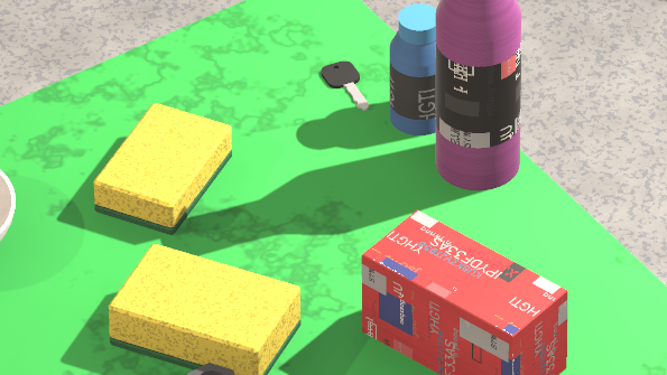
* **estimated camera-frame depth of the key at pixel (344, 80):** 16 feet.
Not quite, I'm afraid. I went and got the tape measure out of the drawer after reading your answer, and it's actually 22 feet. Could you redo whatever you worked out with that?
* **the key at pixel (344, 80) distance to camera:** 22 feet.
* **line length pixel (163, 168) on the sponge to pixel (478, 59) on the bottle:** 1 foot.
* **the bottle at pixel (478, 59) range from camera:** 21 feet.
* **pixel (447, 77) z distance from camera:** 21 feet.
